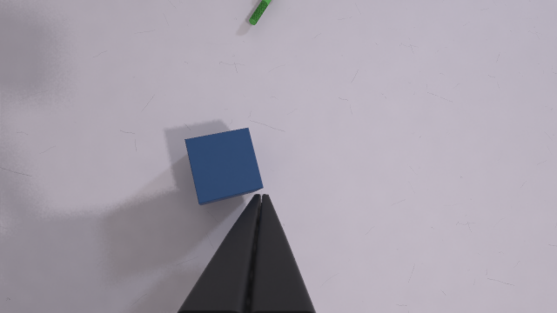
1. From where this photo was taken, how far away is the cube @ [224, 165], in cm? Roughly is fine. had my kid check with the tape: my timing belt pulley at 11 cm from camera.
16 cm
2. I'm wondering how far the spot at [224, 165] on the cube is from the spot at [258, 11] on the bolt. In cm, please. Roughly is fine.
13 cm
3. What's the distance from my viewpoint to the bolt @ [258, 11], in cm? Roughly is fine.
21 cm
